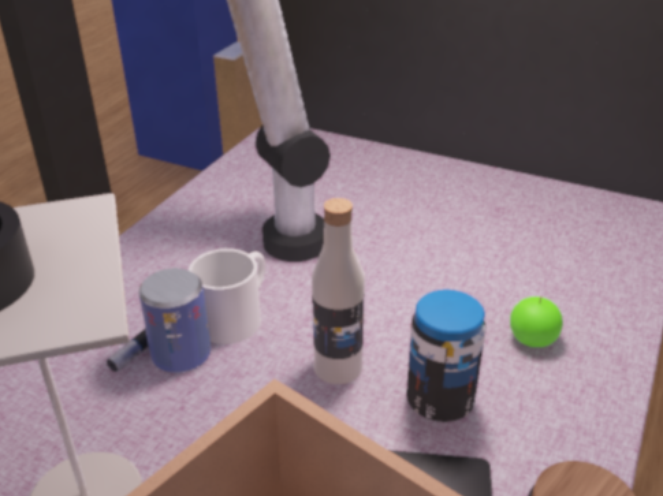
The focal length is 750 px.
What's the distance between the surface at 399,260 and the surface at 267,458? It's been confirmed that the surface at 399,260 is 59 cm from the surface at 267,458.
59 cm
